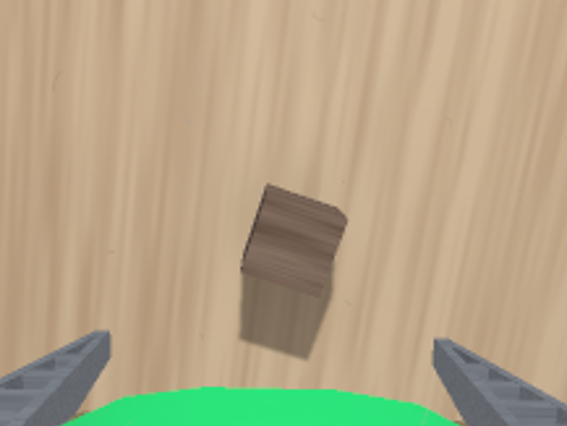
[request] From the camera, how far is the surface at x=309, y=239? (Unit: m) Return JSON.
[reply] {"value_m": 0.14}
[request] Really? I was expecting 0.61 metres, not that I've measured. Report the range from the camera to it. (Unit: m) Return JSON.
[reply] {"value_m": 0.14}
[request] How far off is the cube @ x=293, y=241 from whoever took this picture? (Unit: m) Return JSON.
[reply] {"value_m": 0.14}
